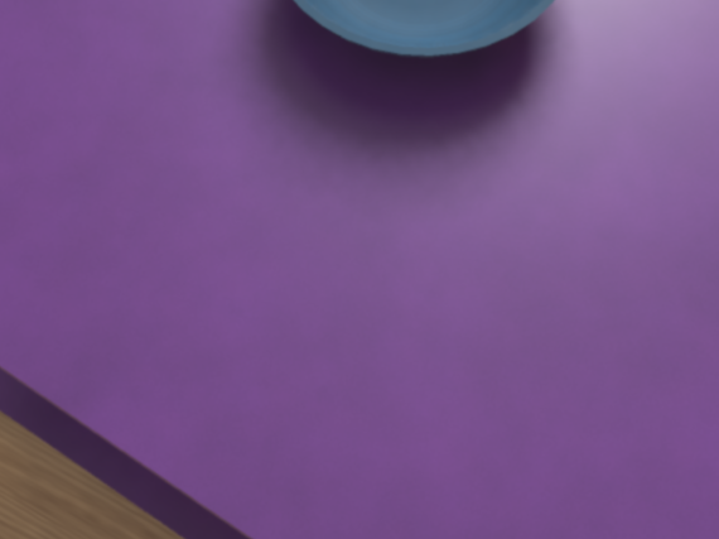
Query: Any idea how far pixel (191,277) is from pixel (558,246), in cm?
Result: 12
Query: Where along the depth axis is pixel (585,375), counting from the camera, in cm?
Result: 35.6
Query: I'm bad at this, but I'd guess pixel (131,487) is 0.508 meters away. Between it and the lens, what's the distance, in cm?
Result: 52.7
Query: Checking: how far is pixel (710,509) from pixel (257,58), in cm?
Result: 21
